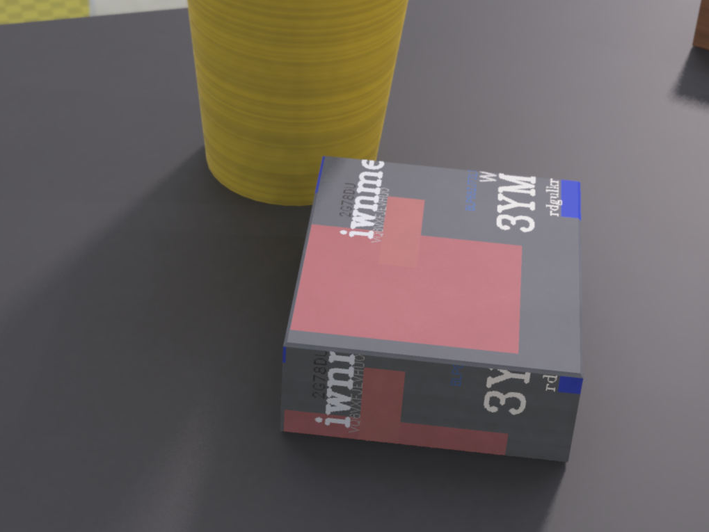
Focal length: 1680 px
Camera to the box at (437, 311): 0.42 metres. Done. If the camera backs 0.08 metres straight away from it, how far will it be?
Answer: Going by the figure you gave, it's 0.5 metres.
